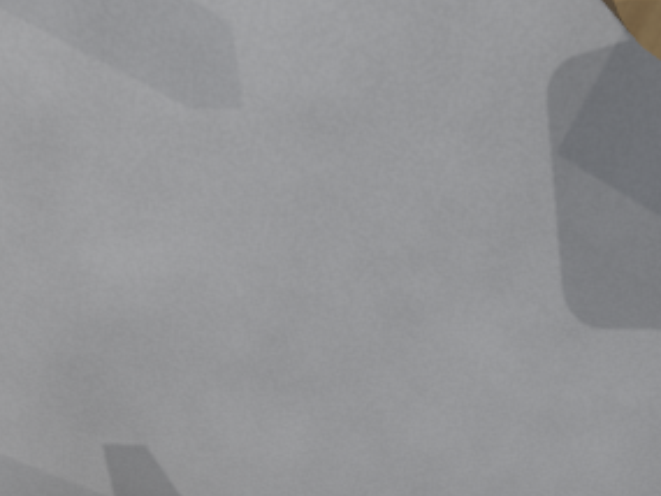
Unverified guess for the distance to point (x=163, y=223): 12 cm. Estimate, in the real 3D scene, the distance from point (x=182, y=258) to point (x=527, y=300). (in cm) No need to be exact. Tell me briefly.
6 cm or so.
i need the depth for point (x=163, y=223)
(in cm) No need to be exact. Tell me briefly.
Close to 14 cm.
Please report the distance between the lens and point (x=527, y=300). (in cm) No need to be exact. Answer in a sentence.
I'd say 13 cm.
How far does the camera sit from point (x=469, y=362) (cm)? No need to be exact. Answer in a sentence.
I'd estimate 14 cm.
